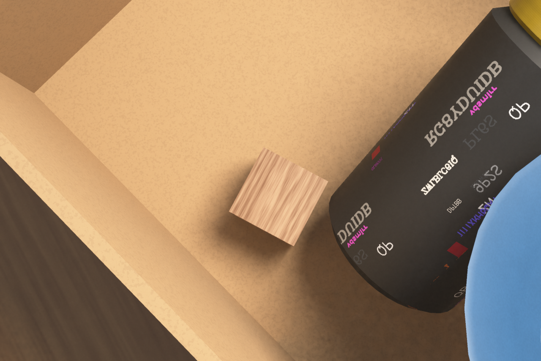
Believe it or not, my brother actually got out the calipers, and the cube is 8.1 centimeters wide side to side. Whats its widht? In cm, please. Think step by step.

Actual size = 8.1 cm (your figure)
So the width is 8.1 cm.
